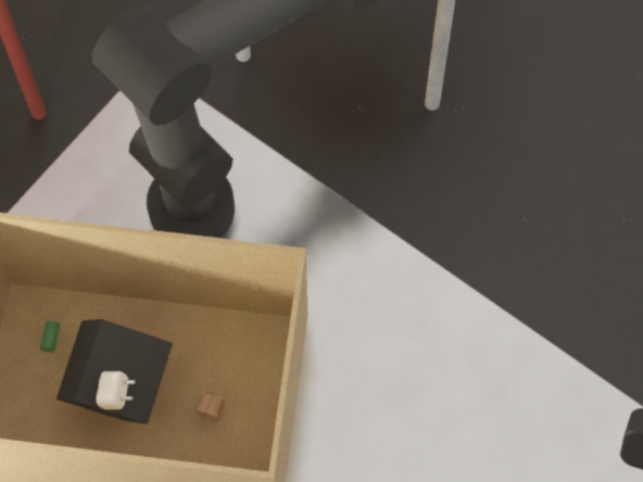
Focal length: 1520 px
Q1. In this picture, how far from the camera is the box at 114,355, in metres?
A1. 1.73 m

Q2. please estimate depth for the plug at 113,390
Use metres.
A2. 1.69 m

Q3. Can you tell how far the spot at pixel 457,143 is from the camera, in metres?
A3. 2.88 m

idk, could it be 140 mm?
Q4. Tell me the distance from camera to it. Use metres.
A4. 2.88 m

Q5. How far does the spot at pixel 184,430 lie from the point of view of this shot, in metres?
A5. 1.82 m

